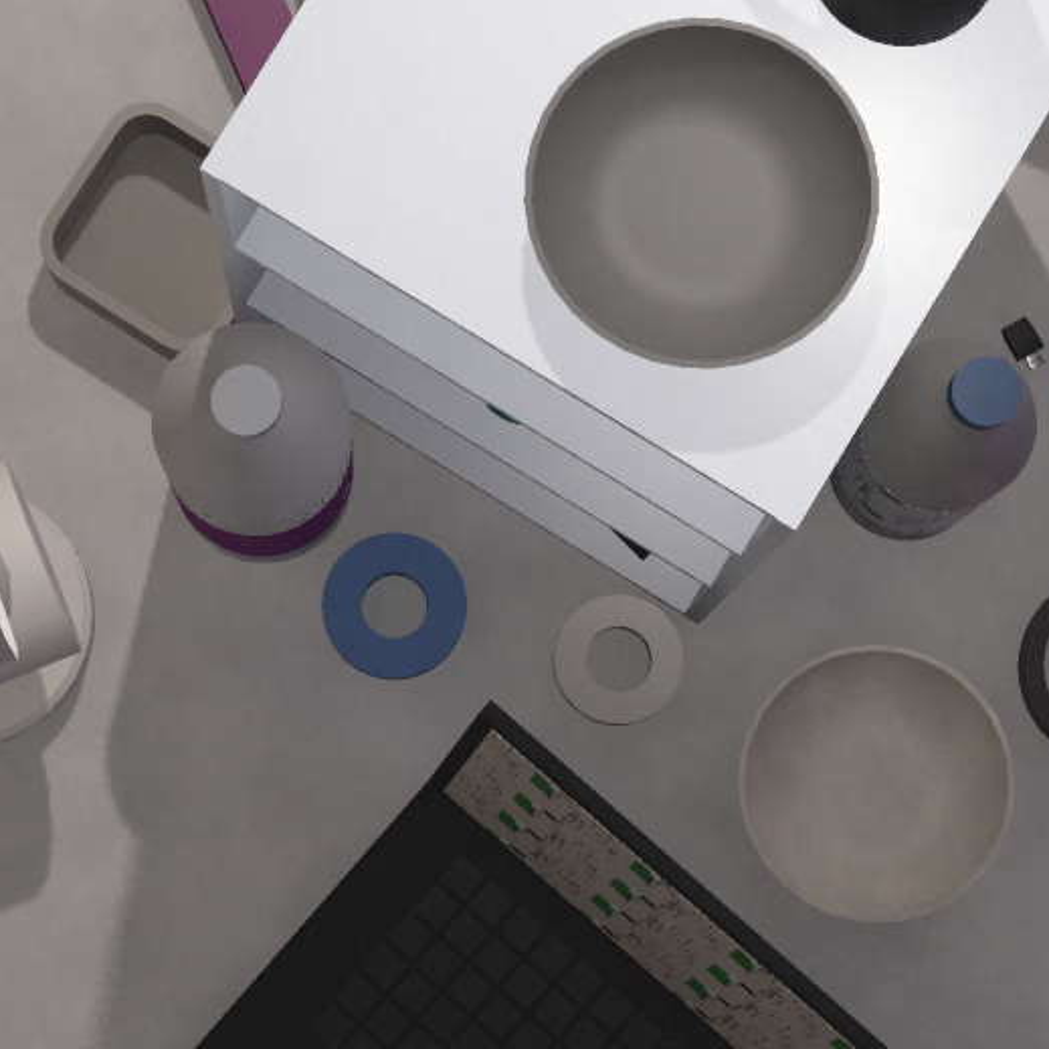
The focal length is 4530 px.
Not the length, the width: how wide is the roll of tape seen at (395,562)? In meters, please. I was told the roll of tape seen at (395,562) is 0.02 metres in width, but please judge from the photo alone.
0.07 metres

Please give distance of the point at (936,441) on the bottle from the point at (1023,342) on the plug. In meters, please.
0.24 metres

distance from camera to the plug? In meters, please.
2.23 metres

